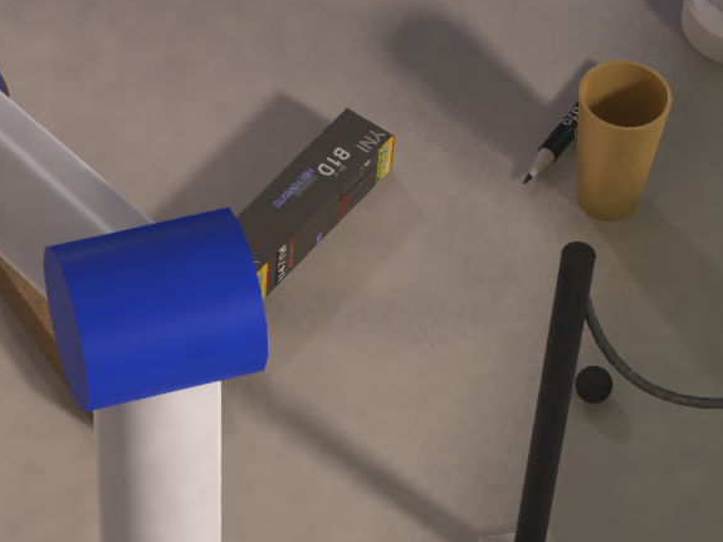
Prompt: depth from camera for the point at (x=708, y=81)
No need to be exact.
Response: 2.5 metres

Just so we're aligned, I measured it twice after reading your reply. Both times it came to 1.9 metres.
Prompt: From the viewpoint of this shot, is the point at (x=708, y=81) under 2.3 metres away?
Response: yes

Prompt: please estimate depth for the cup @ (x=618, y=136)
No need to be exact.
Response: 1.8 metres

